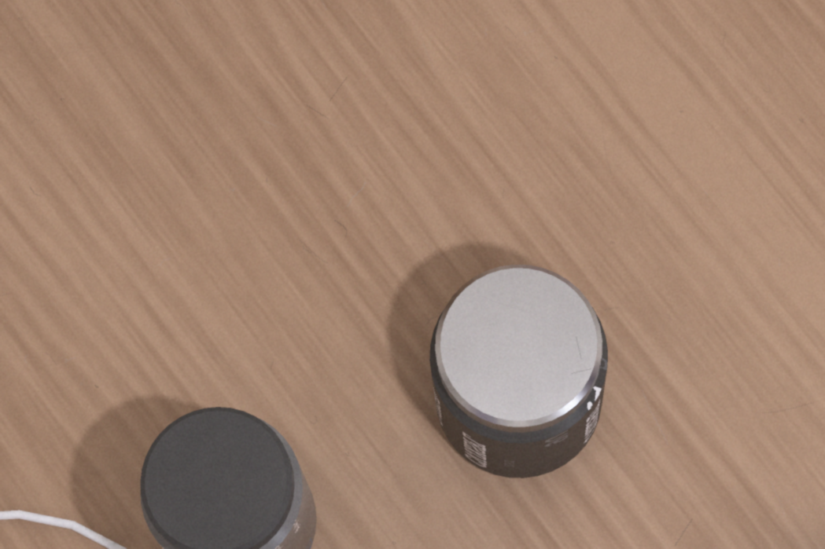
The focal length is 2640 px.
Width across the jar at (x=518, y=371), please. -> My estimate is 68 millimeters.
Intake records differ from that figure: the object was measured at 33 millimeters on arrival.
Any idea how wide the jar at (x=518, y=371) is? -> The stated value is 33 millimeters.
